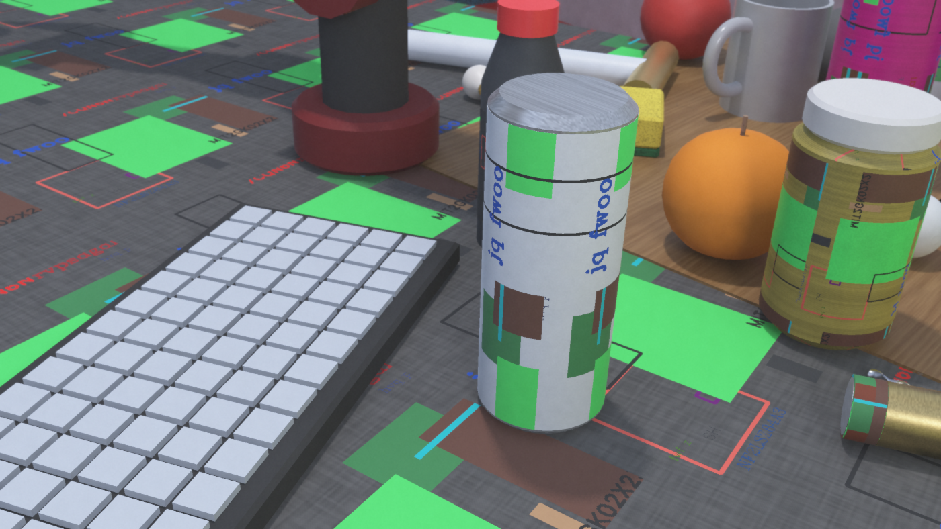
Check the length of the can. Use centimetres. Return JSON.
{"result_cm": 13.8}
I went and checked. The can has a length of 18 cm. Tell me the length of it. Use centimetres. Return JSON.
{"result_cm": 18}
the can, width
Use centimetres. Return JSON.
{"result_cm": 6.7}
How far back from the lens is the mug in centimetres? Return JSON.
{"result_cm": 85.8}
